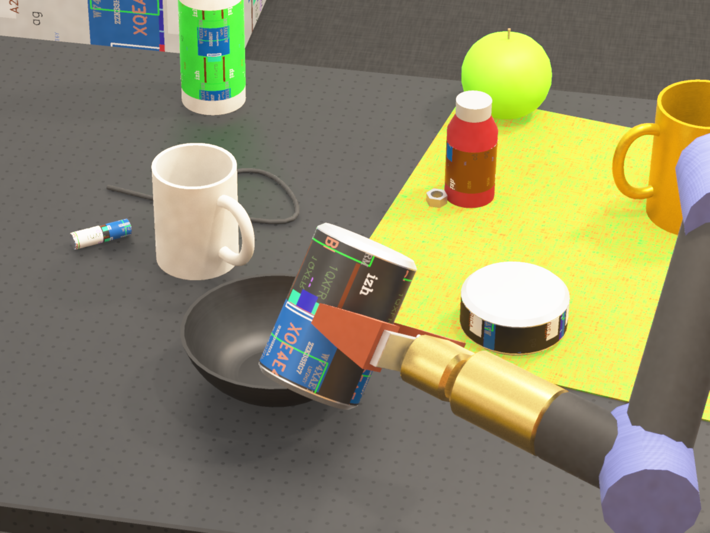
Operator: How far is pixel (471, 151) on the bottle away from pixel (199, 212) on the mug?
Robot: I'd say 0.8 ft.
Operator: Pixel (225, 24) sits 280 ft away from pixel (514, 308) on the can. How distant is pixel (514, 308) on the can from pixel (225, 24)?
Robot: About 1.4 ft, going by the photo. Is 280 ft a typo?
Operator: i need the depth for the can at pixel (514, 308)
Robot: Looks like 5.5 ft.
